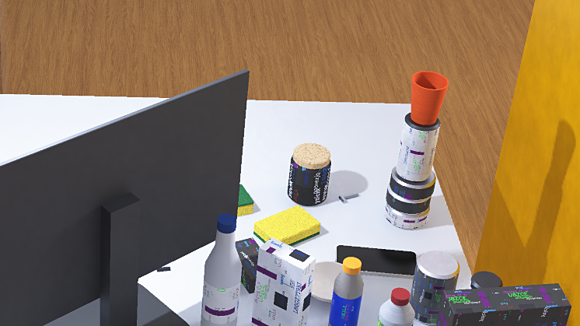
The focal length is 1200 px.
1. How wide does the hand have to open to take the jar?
~0.08 meters.
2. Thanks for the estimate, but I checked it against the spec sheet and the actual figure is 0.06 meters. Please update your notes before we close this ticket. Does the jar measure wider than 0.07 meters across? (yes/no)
No.
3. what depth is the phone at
~1.7 meters.
